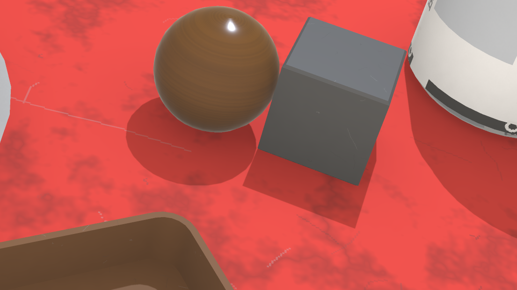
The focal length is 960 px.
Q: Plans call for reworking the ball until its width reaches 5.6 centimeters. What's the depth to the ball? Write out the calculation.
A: Physical size ≈ 4.9 cm
Opposite edges: (153, 69), (279, 69)
Apparent size = 279 - 153 = 126 px
Distance from the camera = focal length × physical size / apparent size = 960 × 4.9 / 126 = 37.3 cm
